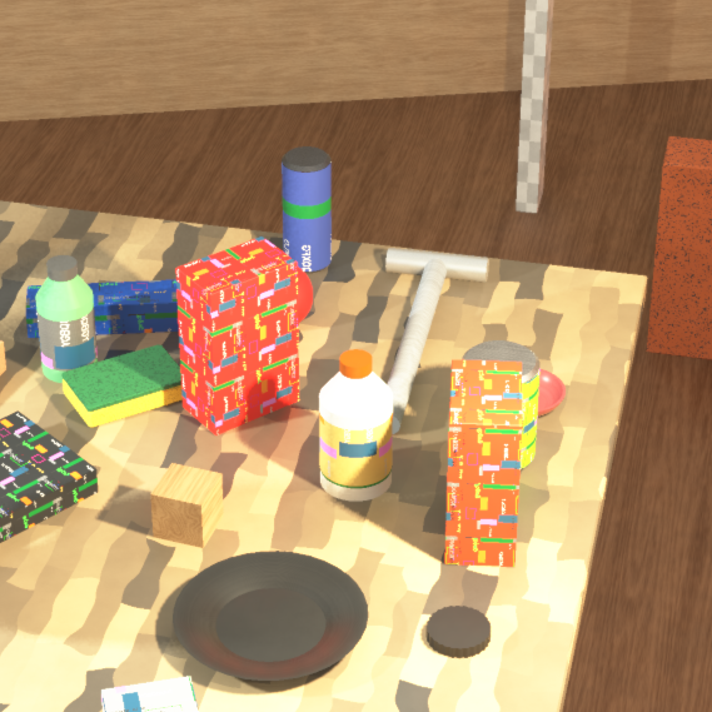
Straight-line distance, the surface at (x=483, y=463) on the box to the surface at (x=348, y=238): 231 cm.
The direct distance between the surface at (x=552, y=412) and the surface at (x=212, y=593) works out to 43 cm.
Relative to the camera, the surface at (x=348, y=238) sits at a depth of 417 cm.
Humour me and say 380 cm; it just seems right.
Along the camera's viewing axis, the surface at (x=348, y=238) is 417 cm out.
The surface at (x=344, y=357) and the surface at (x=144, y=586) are 28 cm apart.
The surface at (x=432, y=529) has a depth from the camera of 198 cm.
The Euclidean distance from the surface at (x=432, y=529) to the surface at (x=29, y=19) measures 271 cm.
